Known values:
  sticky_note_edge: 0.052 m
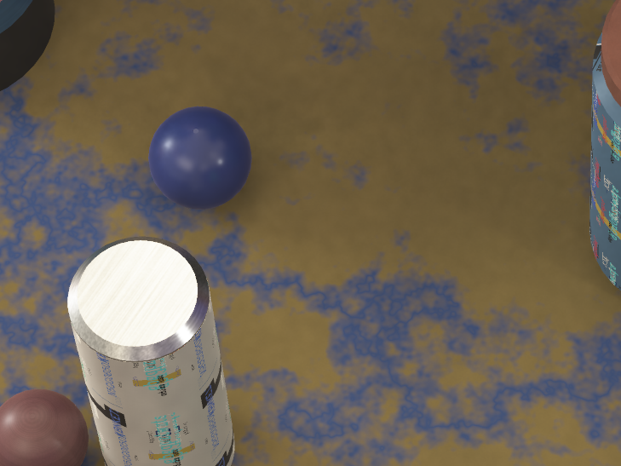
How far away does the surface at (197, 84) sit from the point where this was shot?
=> Around 1.56 m
